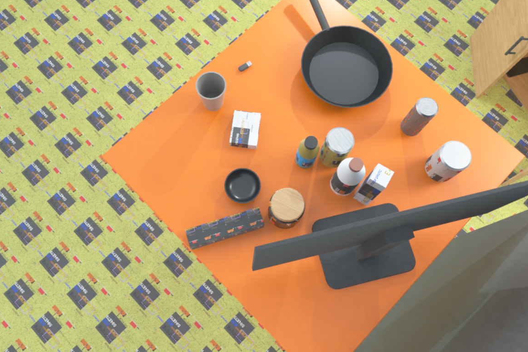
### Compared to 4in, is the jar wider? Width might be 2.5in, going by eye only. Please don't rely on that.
Nope.

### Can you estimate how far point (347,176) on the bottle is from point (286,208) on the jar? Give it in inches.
6.1in.

